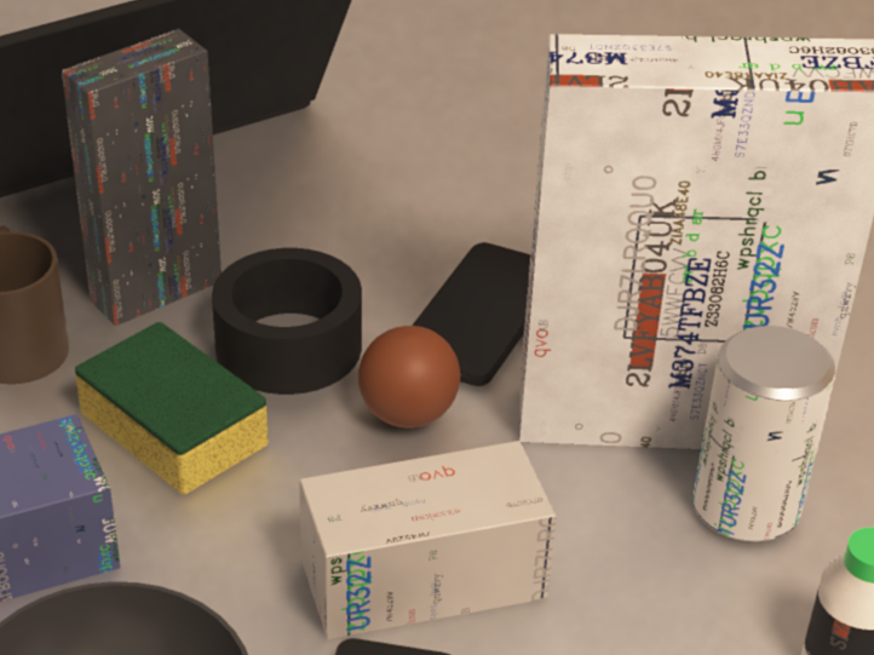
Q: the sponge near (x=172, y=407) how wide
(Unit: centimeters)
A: 8.2 centimetres.
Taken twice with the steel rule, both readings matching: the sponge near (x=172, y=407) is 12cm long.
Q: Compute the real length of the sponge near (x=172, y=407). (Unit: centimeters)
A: 12 centimetres.
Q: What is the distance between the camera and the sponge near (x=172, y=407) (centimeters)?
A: 115.5 centimetres.
